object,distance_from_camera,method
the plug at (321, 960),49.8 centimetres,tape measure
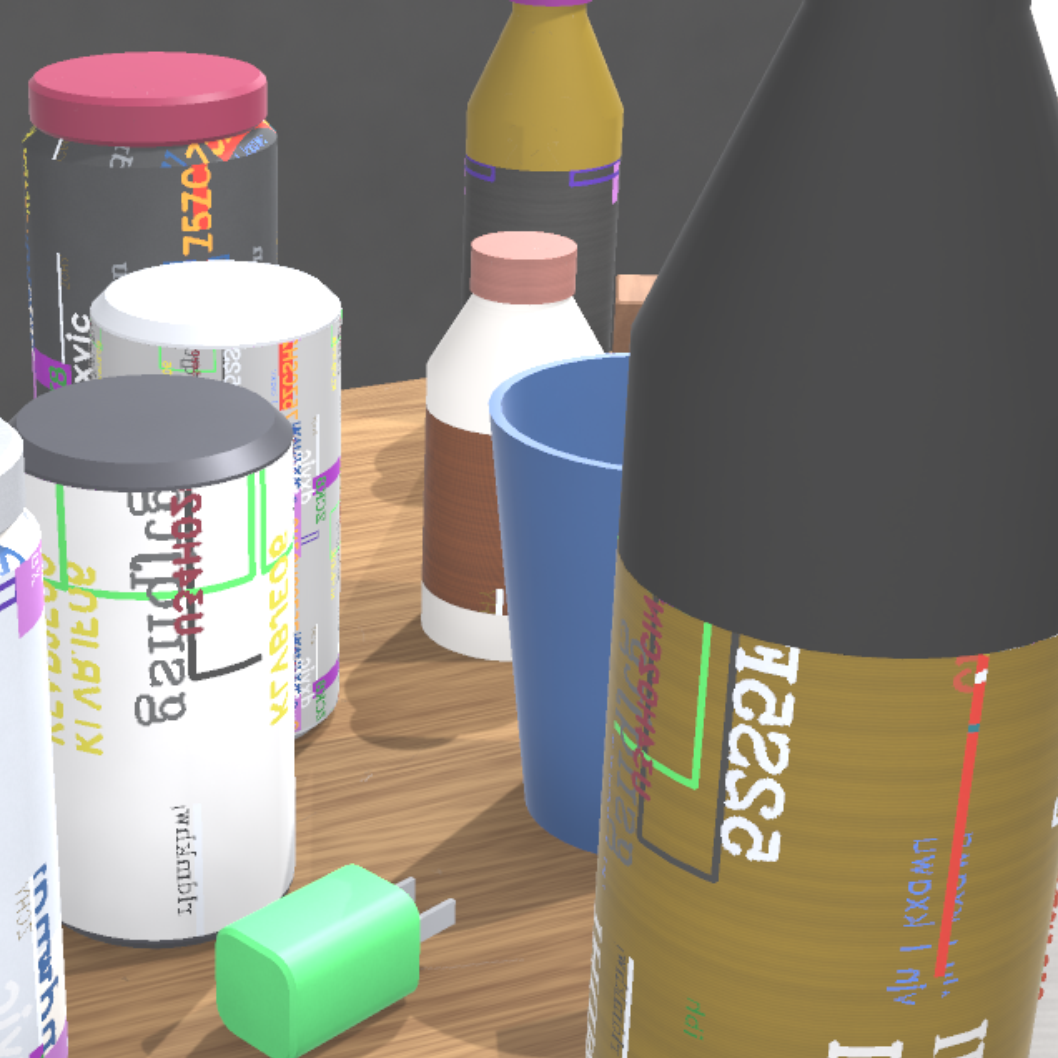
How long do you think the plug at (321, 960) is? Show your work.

Distance from the camera = 49.8 cm, as given
Edges: (219, 1015), (417, 907)
Span in the image = sqrt((417 - 219)^2 + (1015 - 907)^2) = 226 px
Focal length ≈ 2260 px
Real span = distance from the camera * span in the image / focal length = 49.8 * 226 / 2260 = 5.0 cm
